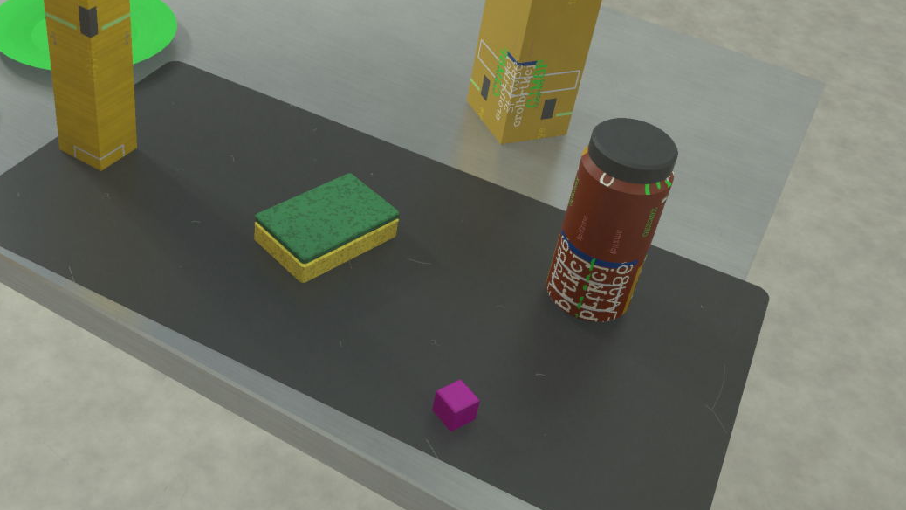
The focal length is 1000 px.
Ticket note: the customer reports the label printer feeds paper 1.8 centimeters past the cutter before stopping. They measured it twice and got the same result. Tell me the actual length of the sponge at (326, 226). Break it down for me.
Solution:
Distance ≈ 72.8 cm
Edges: (270, 253), (381, 197)
Span in the image = √((381 − 270)² + (253 − 197)²) = 124 px
Physical span = distance × span in the image / focal length = 72.8 × 124 / 1000 = 9.0 cm
